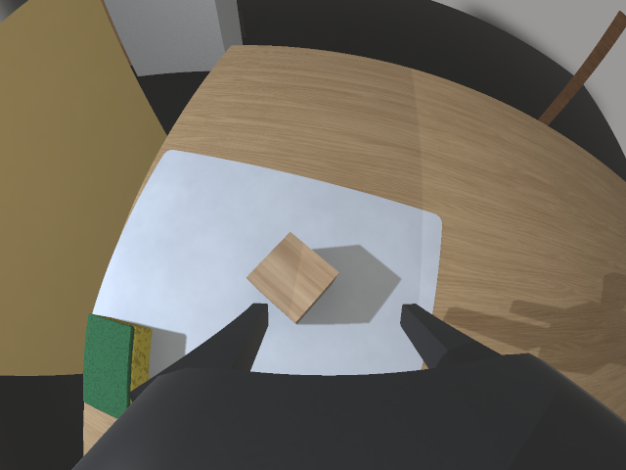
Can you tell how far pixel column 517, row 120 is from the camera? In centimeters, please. 36.3 cm
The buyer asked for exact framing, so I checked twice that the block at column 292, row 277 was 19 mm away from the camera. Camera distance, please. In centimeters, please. About 19.4 cm, going by the photo. Is 19 mm a typo?
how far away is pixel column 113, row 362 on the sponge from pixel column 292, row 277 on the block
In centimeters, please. 18.3 cm
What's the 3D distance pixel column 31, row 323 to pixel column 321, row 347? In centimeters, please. 57.4 cm
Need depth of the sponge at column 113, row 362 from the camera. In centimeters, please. 16.7 cm
